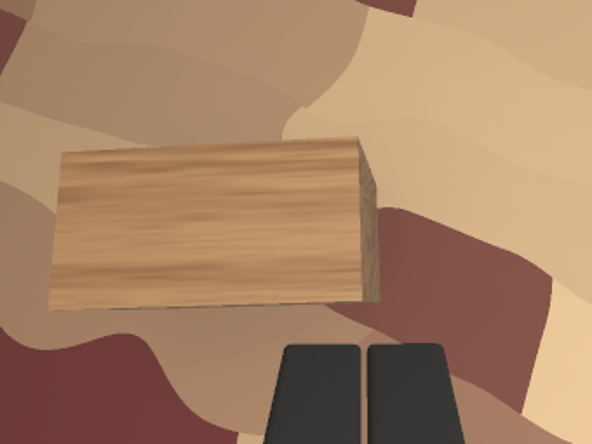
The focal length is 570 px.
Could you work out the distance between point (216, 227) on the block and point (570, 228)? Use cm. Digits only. 12.6
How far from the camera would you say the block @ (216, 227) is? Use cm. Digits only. 15.7
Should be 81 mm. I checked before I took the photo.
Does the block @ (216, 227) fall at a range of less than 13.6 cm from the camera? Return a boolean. true
